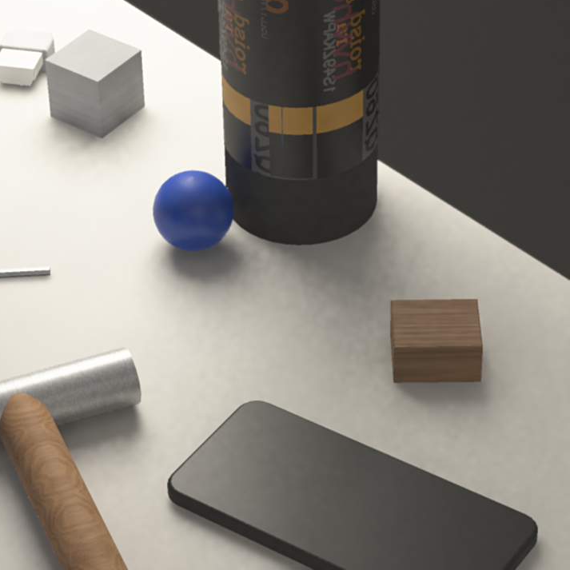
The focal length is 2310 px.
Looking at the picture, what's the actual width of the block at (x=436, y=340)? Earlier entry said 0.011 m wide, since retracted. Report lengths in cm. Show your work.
Depth ≈ 103.9 cm
Endpoints: (391, 341), (481, 340)
Apparent size = √((481 − 391)² + (341 − 340)²) = 90 px
True size = depth × apparent size / focal length = 103.9 × 90 / 2310 = 4.0 cm
